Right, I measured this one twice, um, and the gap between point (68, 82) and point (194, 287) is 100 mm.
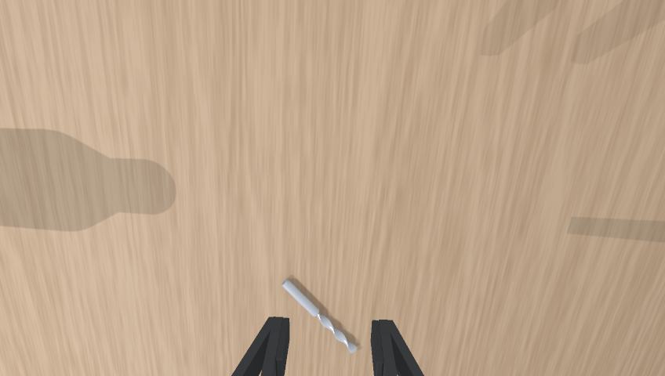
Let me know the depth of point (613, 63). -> about 150 mm
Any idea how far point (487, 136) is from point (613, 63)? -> about 48 mm
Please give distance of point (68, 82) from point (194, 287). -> 100 mm
